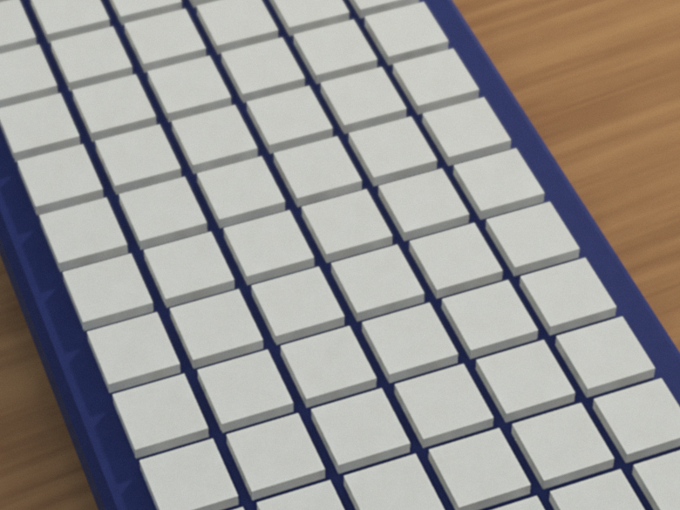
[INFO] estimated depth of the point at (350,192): 51.7 cm.
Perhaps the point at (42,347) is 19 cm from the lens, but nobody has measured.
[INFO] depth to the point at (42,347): 48.8 cm.
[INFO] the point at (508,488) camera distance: 45.4 cm.
